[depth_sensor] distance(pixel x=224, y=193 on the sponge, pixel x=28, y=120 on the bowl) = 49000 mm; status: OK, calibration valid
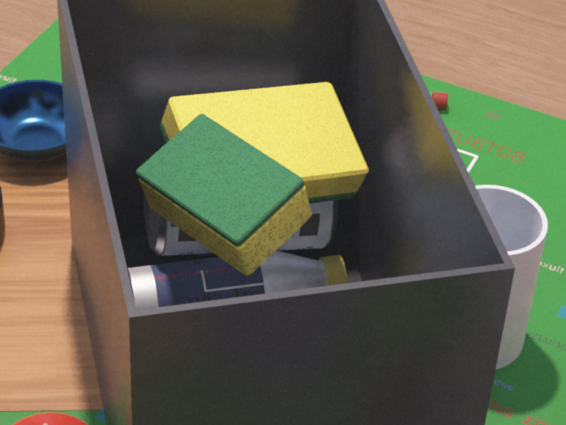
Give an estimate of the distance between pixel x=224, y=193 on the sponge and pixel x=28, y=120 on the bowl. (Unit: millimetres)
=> I think there's been a mix-up: it looks like 383 mm, not 49000 mm.
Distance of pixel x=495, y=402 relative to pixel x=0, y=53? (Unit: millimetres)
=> About 1971 mm
